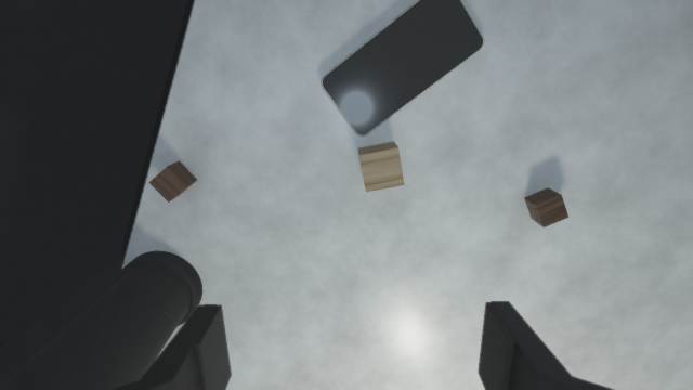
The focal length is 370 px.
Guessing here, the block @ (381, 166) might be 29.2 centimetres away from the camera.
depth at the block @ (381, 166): 34.5 centimetres
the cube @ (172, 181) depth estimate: 36 centimetres
